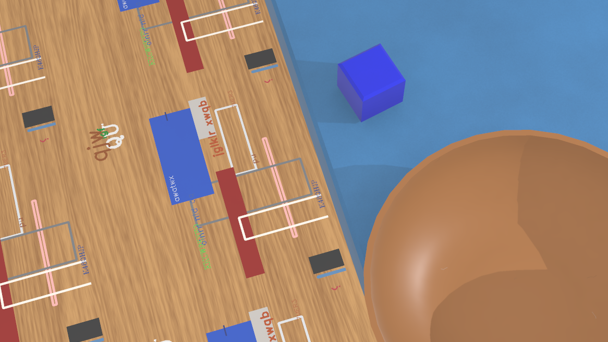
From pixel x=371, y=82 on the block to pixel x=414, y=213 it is 7.3 centimetres.
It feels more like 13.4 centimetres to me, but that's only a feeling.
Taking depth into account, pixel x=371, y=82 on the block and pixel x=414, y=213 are 7.3 centimetres apart.
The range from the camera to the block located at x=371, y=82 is 53.5 centimetres.
